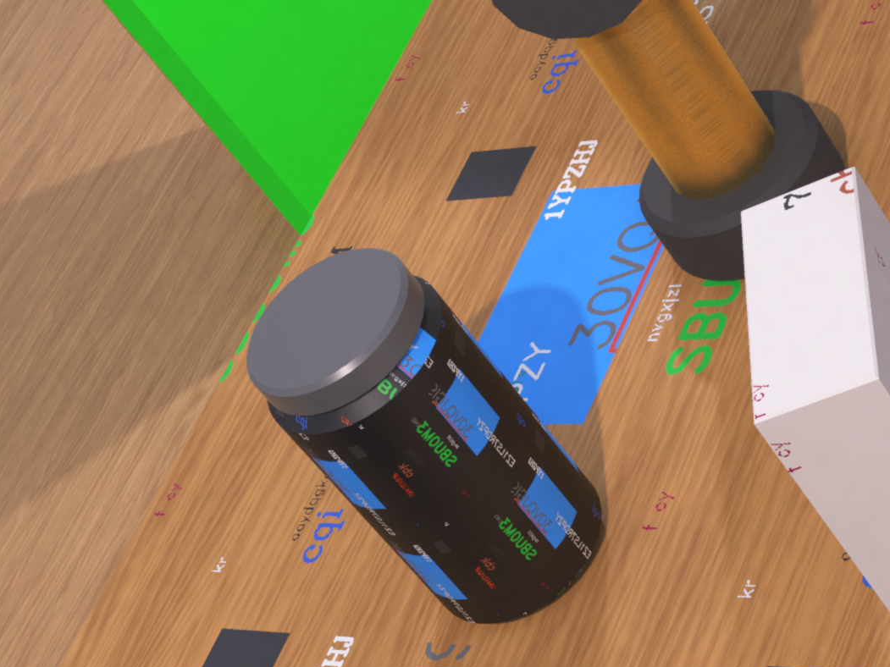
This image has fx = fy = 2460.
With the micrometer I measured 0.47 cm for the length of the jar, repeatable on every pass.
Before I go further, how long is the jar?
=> About 15.7 cm, going by the photo. Is 0.47 cm a typo?
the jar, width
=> Approximately 7.4 cm.
